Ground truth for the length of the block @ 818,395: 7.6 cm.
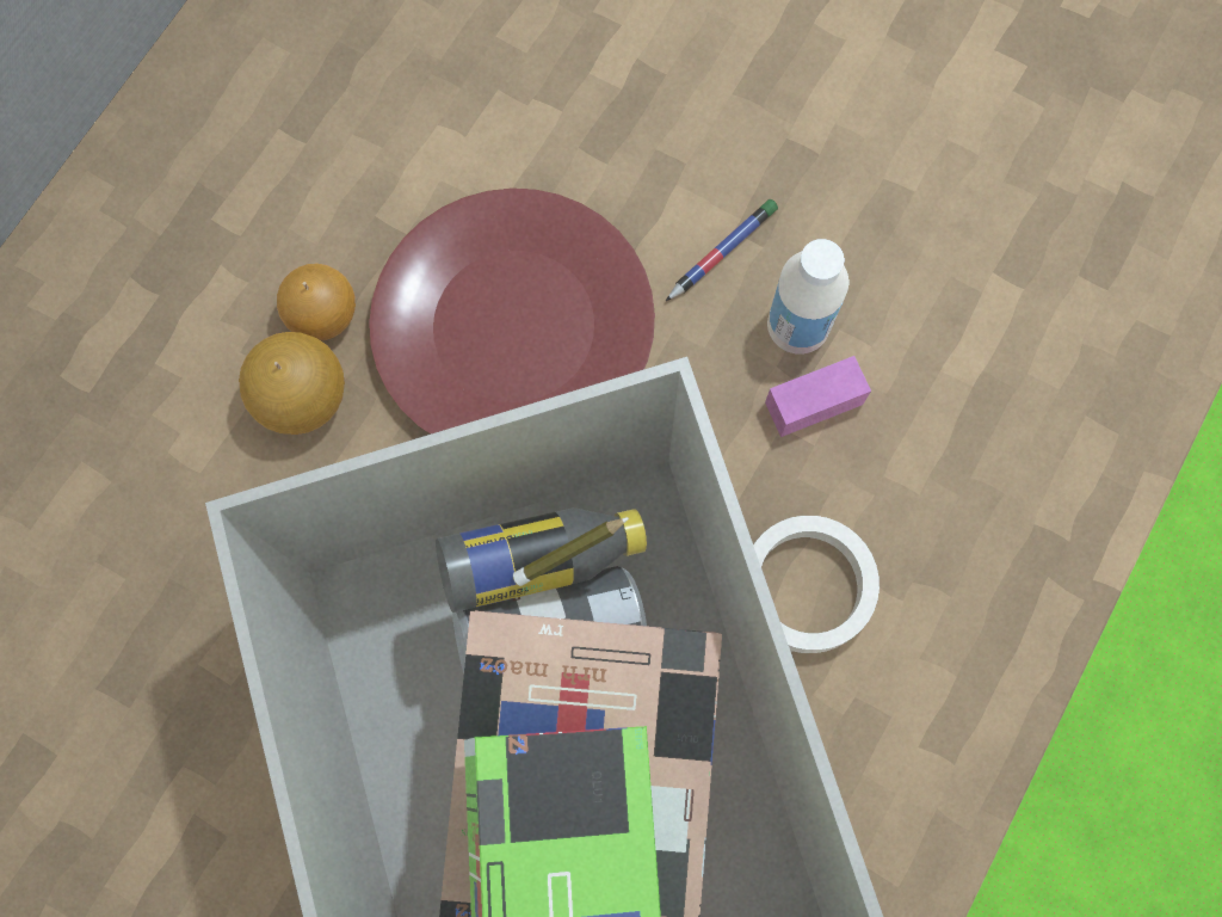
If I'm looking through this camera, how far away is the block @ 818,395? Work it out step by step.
Physical span: about 7.6 cm (given)
Opposite edges: (771, 414), (864, 377)
Span in the image = sqrt((864 - 771)^2 + (414 - 377)^2) = 100 px
Focal length: about 1260 px
Distance = focal length * physical span / span in the image = 1260 * 7.6 / 100 = 95.8 cm
